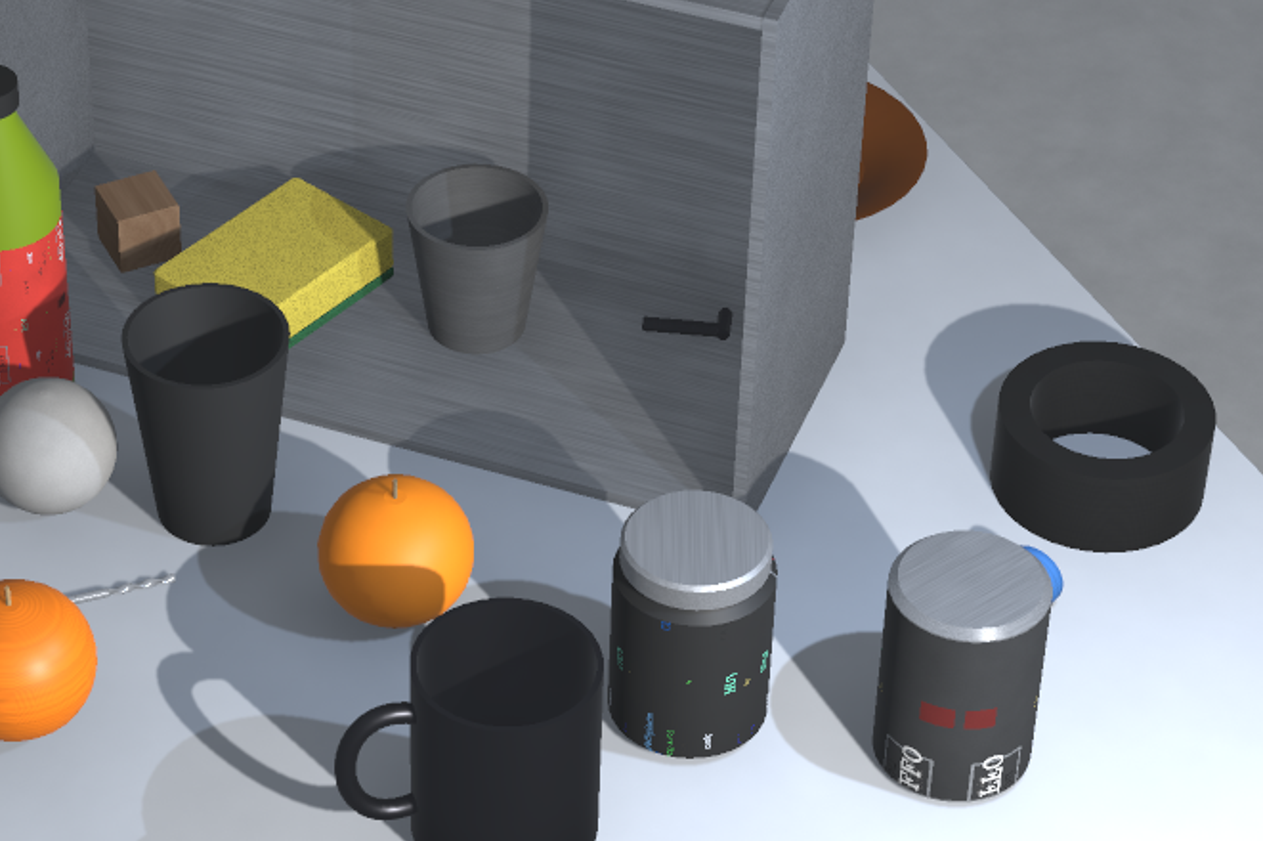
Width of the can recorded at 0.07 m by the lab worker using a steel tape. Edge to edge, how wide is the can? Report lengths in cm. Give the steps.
Real span ≈ 7.0 cm (from the question)
No estimate is needed, so the answer is 7.0 cm.
